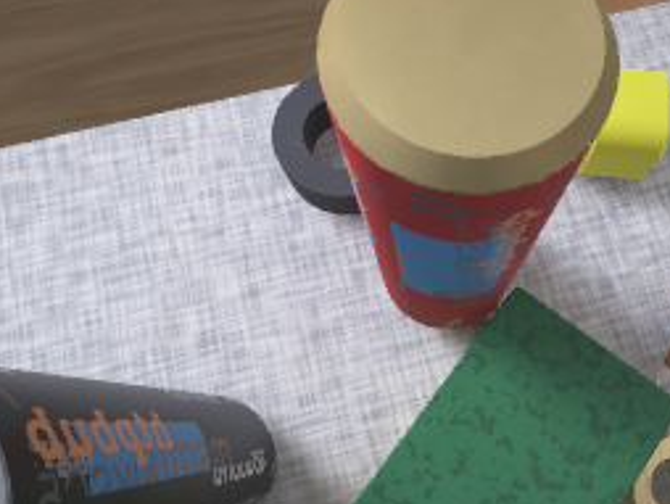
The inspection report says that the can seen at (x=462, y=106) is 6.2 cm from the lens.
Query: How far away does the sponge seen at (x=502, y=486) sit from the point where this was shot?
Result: The depth is 11.4 cm.
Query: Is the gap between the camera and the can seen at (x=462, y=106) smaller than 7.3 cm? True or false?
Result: True
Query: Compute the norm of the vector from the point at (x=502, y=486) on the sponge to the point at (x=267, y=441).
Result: Straight line: 6.5 cm.
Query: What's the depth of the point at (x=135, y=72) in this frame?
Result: It's 53 cm away.
